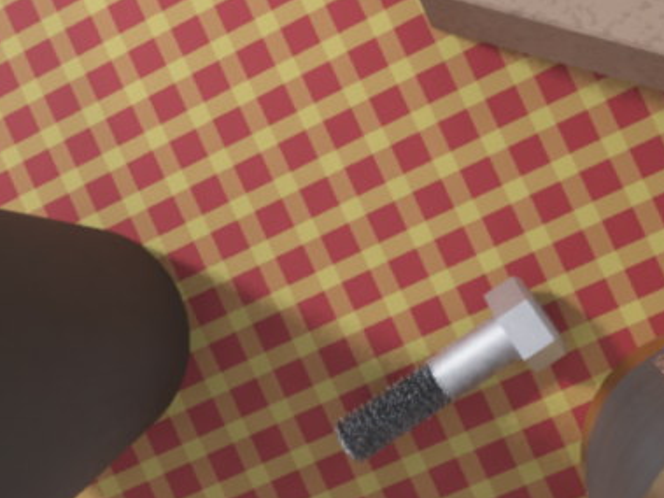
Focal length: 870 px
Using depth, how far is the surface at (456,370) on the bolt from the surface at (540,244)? approximately 37 millimetres
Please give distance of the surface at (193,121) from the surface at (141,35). approximately 26 millimetres
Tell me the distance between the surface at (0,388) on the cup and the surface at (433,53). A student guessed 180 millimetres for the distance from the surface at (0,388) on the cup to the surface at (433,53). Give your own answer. approximately 128 millimetres
